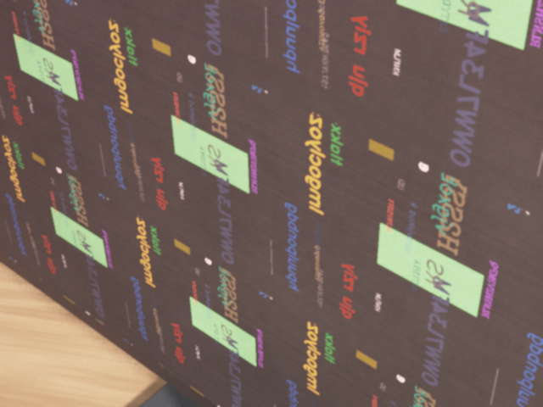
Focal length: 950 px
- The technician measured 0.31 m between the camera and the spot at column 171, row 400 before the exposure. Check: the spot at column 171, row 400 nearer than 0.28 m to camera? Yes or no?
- No
